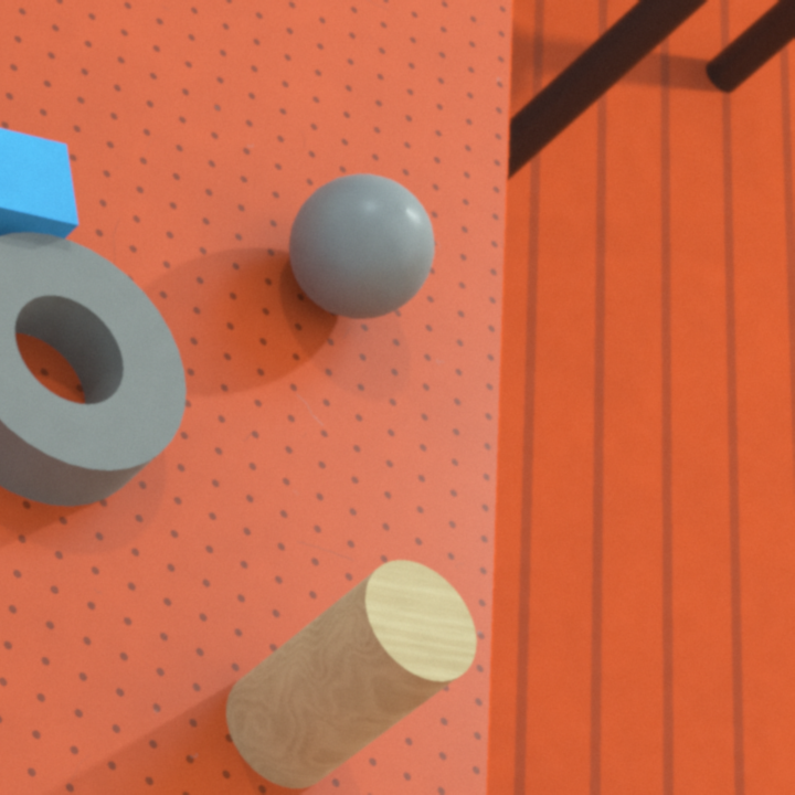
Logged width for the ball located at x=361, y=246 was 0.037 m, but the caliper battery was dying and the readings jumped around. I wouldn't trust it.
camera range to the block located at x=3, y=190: 0.912 m
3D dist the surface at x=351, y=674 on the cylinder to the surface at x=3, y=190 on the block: 0.155 m
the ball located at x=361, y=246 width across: 0.039 m
